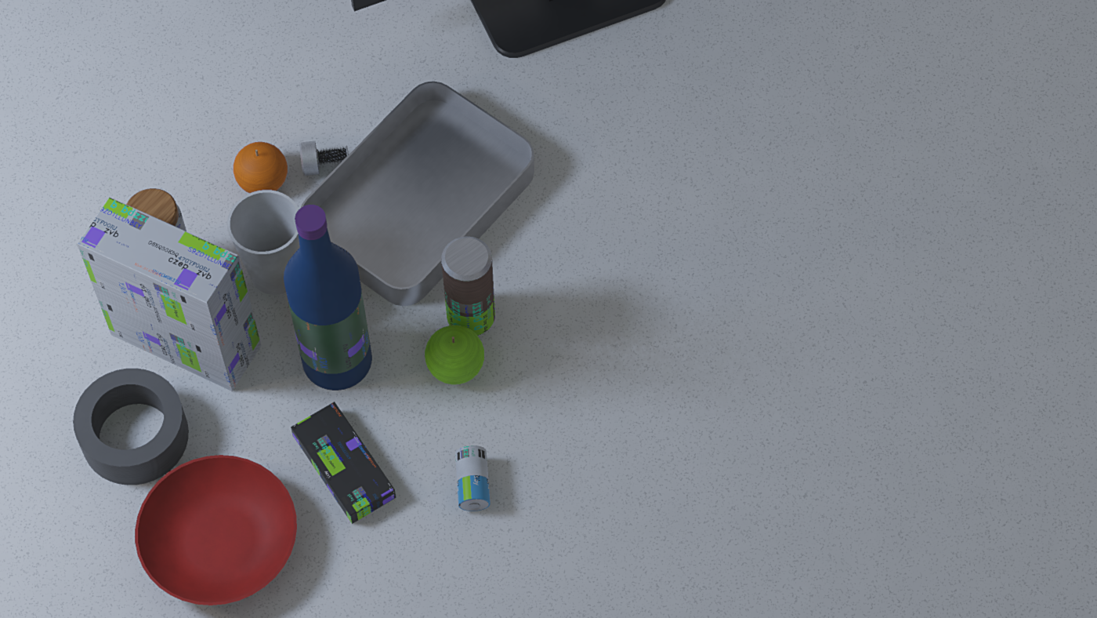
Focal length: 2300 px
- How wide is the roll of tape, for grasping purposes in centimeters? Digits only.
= 11
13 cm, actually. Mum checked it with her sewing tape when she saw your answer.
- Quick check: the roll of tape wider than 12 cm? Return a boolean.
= true
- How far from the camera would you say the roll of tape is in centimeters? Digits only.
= 281
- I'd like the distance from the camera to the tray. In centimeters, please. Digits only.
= 298
